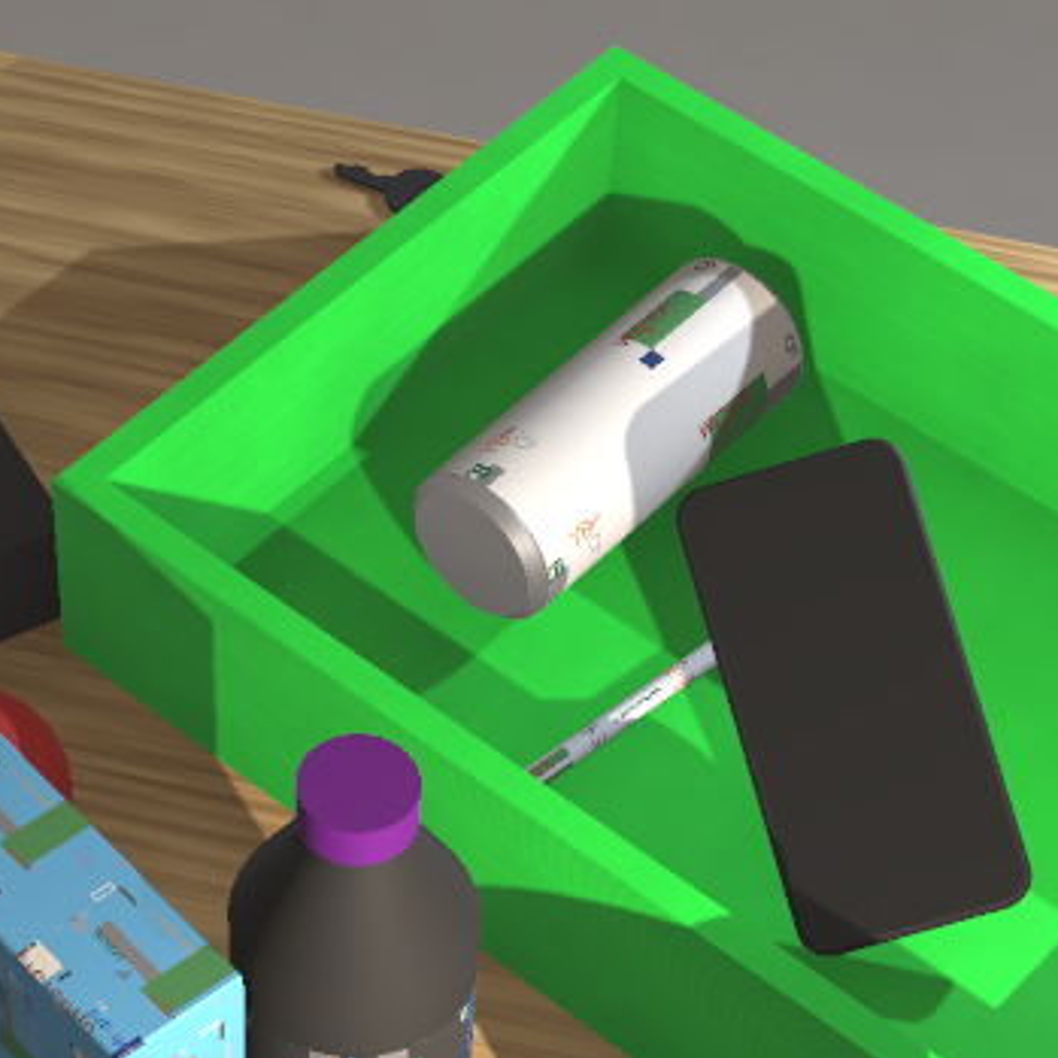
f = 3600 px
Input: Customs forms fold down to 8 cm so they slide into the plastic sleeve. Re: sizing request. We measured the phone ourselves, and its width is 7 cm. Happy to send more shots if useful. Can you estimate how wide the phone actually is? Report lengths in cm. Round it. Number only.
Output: 7
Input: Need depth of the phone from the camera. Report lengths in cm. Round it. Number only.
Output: 106
